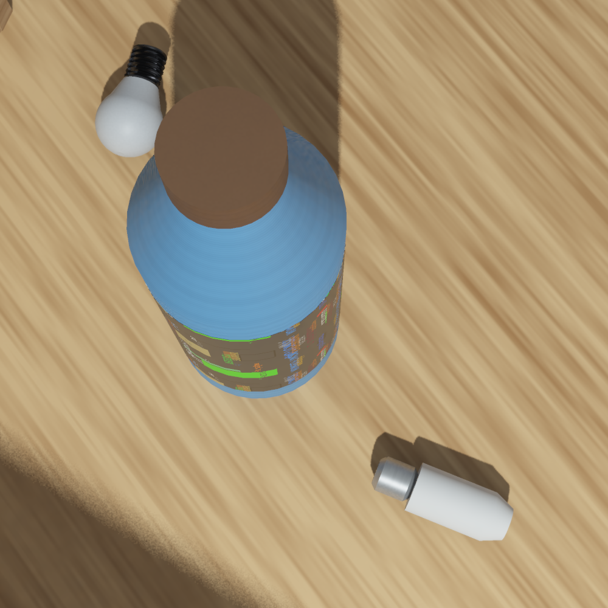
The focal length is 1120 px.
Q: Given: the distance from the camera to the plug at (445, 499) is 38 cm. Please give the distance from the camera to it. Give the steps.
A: Depth: about 38.0 cm (your figure)
So the depth is 38.0 cm.
